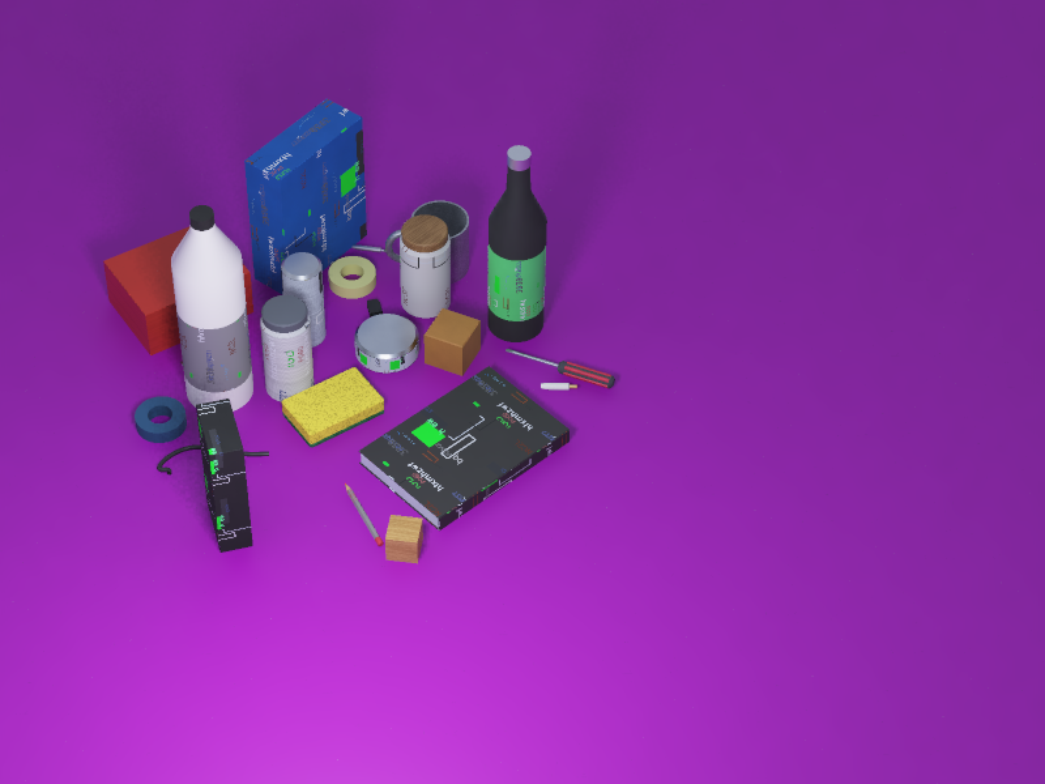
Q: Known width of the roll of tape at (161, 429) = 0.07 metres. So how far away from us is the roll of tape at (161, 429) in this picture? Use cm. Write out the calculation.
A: Actual size ≈ 7.0 cm (as stated)
Endpoints: (135, 419), (186, 419)
Size in the image = 186 - 135 = 51 px
Focal length ≈ 2430 px
Depth = focal length × actual size / size in the image = 2430 × 7.0 / 51 = 333.5 cm
